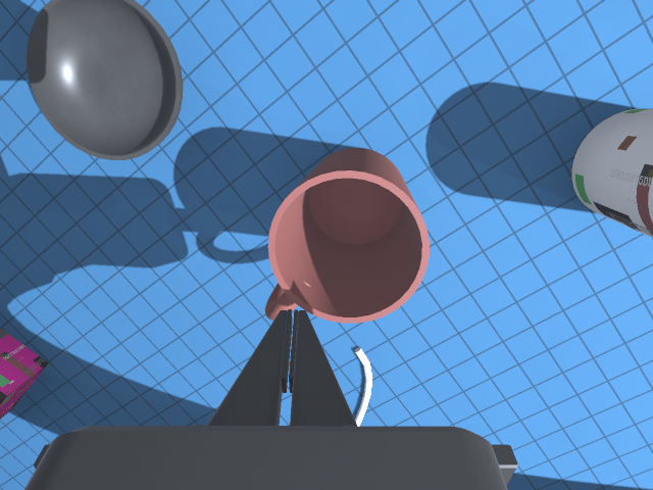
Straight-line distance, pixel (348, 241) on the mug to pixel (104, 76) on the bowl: 19.6 cm.
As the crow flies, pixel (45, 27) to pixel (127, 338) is 22.8 cm.
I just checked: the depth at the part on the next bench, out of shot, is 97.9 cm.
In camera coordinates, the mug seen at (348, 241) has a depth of 28.2 cm.
